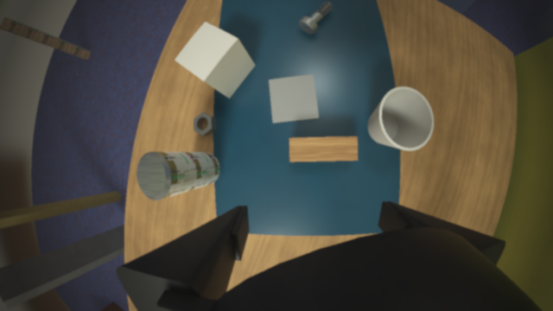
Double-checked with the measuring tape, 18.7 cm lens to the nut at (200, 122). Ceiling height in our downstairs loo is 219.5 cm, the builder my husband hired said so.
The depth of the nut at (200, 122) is 18.7 cm.
